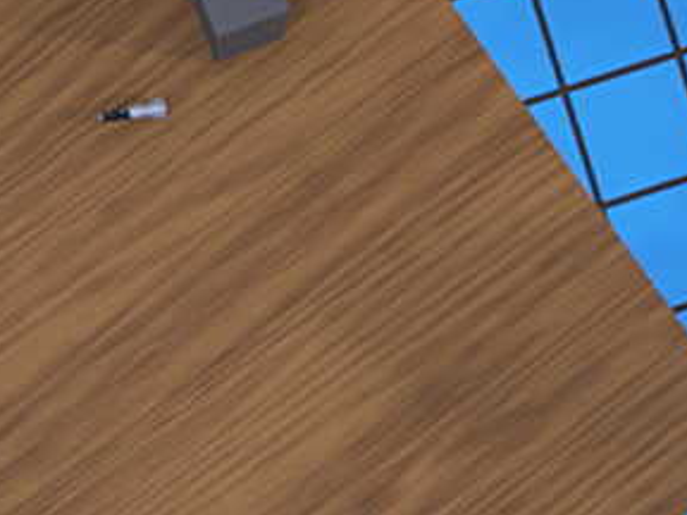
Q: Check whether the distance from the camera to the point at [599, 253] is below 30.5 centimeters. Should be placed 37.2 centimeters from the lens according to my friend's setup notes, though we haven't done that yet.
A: No
